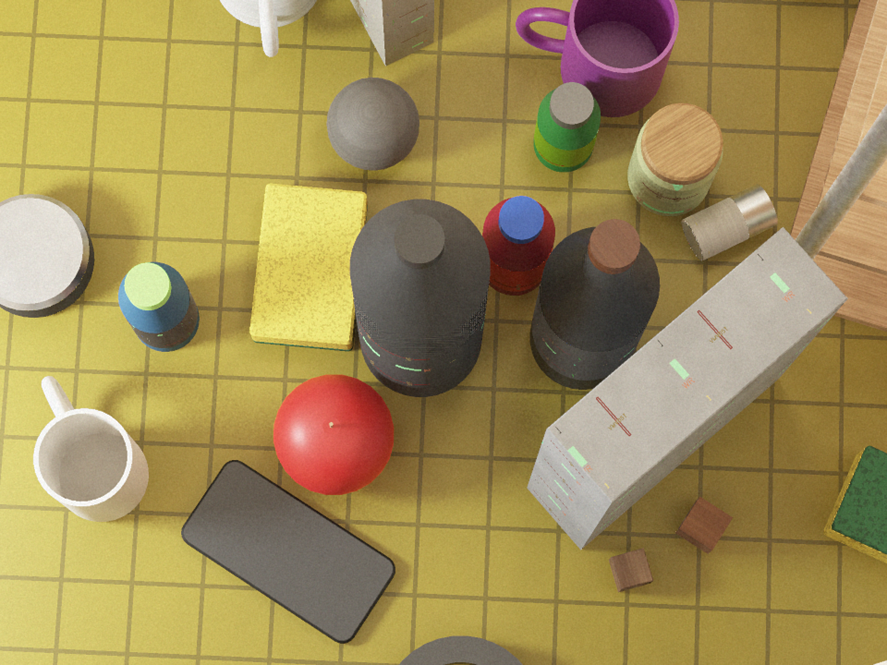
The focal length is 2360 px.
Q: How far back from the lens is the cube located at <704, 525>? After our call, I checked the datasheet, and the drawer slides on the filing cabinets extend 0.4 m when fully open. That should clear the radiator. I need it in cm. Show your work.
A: True span ≈ 2.8 cm
Edges: (687, 514), (721, 536)
Span in pixels = √((721 − 687)² + (536 − 514)²) = 40 px
Depth = focal length × true span / span in pixels = 2360 × 2.8 / 40 = 165.2 cm
